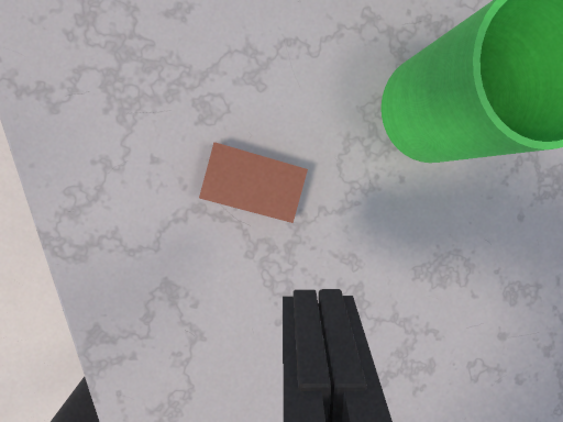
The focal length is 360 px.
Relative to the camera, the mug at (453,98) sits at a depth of 6 inches.
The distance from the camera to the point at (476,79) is 5.4 inches.
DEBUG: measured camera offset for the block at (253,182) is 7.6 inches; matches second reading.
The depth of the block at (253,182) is 7.6 inches.
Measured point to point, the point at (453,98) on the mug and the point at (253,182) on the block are 4 inches apart.
